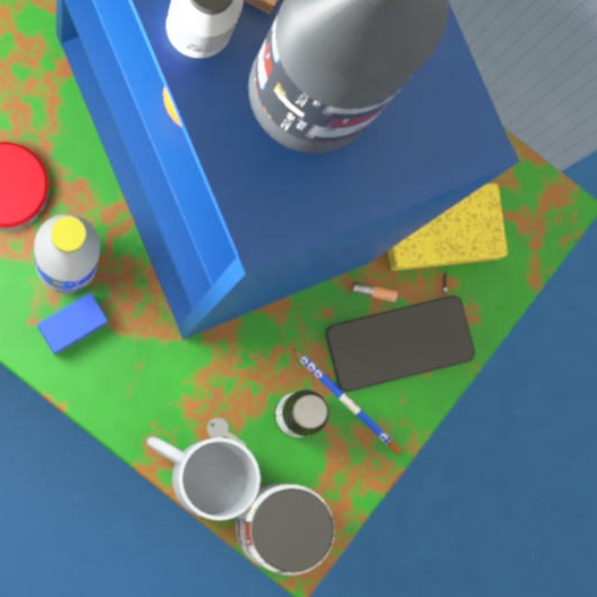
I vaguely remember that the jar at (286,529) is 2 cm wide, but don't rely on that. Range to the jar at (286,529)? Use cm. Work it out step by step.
Physical size ≈ 8.1 cm
Opposite edges: (254, 502), (323, 559)
Apparent size = sqrt((323 - 254)^2 + (559 - 502)^2) = 89 px
Focal length ≈ 1910 px
Distance from the camera = focal length * physical size / apparent size = 1910 * 8.1 / 89 = 173.8 cm
